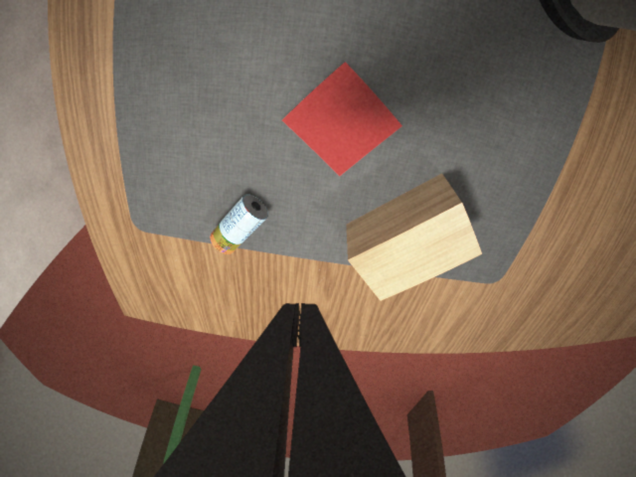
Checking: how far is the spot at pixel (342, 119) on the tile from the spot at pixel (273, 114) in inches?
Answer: I'd say 1.9 inches.
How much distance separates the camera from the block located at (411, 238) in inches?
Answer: Approximately 8.2 inches.
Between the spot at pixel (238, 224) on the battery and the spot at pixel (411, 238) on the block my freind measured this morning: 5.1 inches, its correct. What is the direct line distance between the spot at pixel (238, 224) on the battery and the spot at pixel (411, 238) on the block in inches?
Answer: 5.1 inches
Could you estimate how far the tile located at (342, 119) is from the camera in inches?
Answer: Depth: 8 inches.
